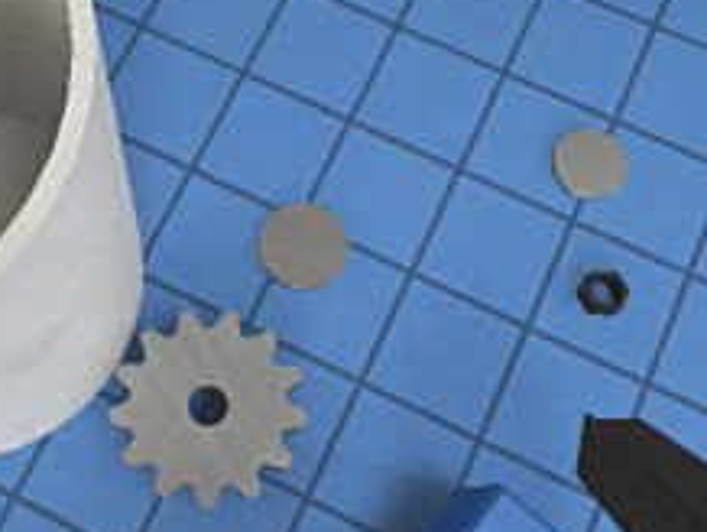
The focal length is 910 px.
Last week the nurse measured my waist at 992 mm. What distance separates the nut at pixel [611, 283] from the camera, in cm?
23 centimeters
